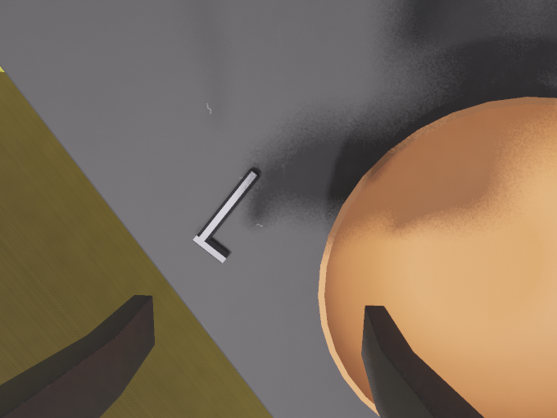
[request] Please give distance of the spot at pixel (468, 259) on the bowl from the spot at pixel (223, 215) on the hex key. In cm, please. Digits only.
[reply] 14
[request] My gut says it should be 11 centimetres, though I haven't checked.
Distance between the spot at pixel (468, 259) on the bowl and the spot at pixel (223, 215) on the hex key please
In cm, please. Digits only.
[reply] 14
